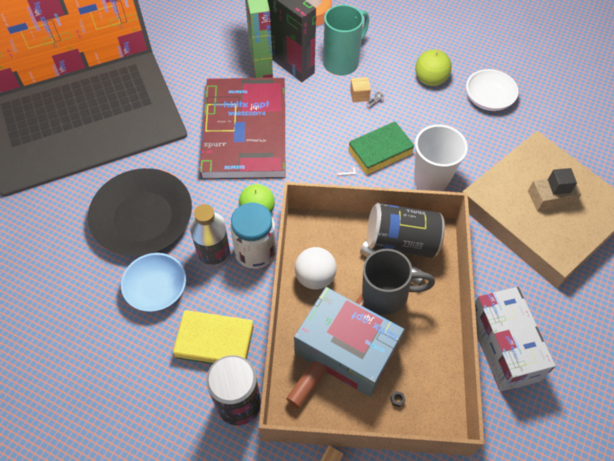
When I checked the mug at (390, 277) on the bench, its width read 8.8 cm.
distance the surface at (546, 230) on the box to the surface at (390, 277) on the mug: 27.3 cm
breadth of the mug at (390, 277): 8.8 cm
